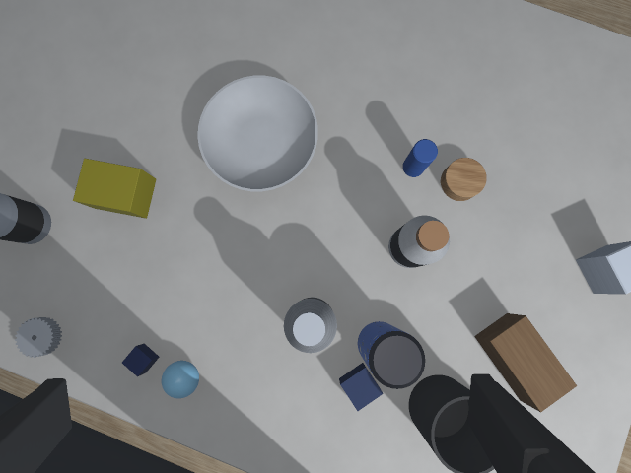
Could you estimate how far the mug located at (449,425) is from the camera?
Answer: 20.7 in, roughly.
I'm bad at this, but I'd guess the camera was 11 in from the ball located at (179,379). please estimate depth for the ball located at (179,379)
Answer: Estimated at 19.6 in.
